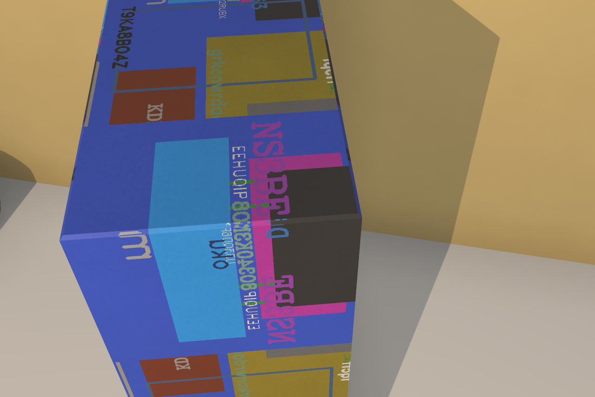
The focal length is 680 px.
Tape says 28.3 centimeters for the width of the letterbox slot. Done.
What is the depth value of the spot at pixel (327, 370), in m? 0.19
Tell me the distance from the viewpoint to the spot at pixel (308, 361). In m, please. 0.186
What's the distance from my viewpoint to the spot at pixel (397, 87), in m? 0.319
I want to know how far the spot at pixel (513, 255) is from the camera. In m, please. 0.386
